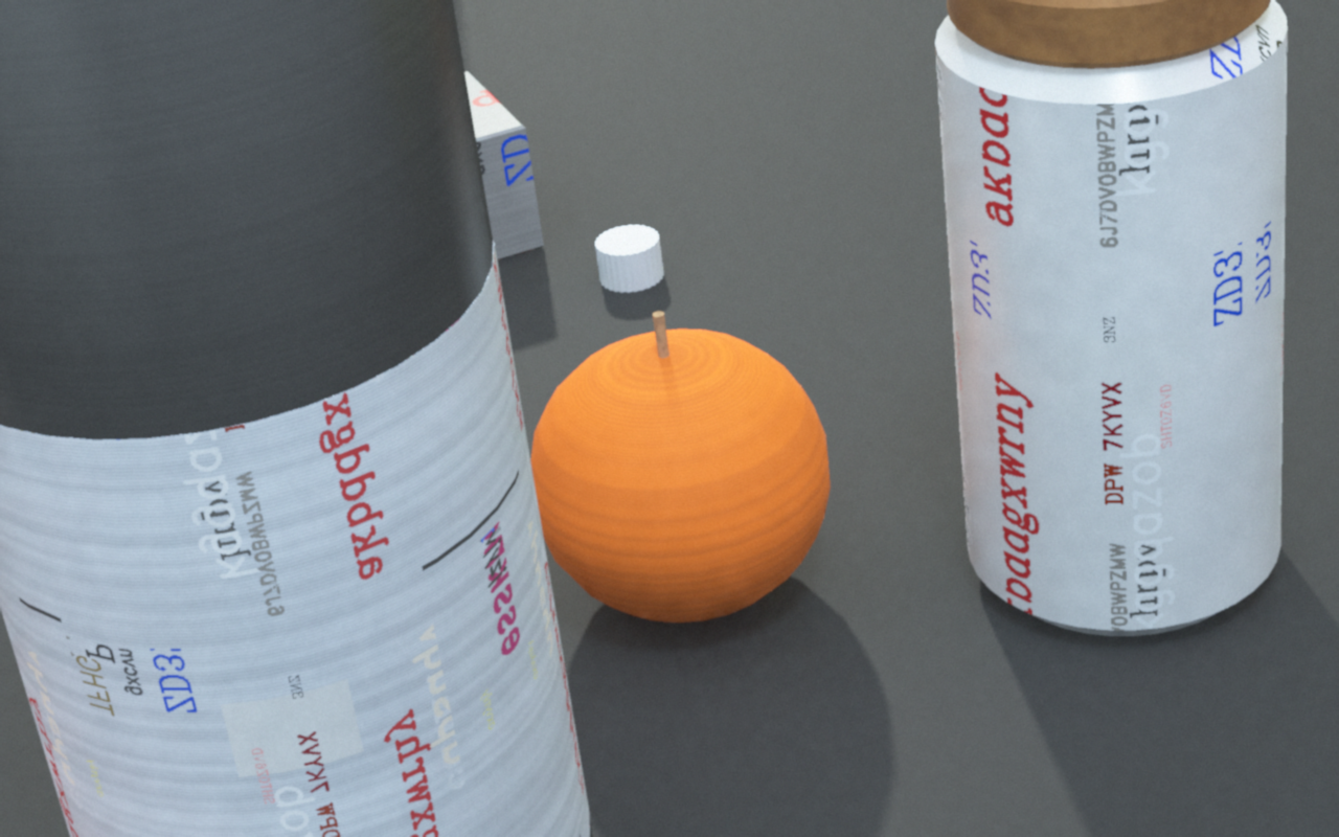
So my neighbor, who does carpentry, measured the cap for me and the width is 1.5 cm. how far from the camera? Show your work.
Real span = 1.5 cm (given)
Edge pixels: (597, 263), (661, 254)
Apparent span = sqrt((661 - 597)^2 + (263 - 254)^2) = 65 px
Focal length ≈ 2560 px
Distance = focal length * real span / apparent span = 2560 * 1.5 / 65 = 59.1 cm
